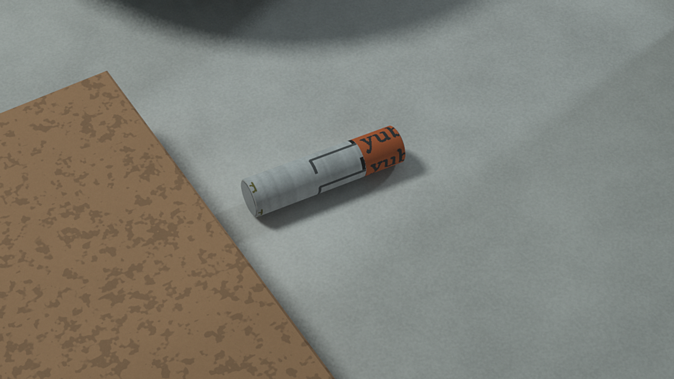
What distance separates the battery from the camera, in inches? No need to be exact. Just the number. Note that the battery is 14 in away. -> 14
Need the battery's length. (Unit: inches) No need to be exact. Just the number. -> 2
